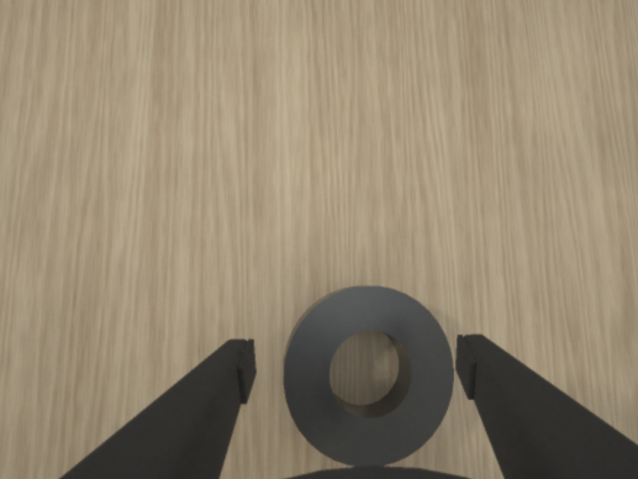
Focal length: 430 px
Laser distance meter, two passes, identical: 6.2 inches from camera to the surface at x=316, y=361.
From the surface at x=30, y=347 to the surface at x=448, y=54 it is 8.2 inches.
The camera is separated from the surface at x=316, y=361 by 6.2 inches.
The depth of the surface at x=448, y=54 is 7.7 inches.
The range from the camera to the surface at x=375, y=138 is 7.4 inches.
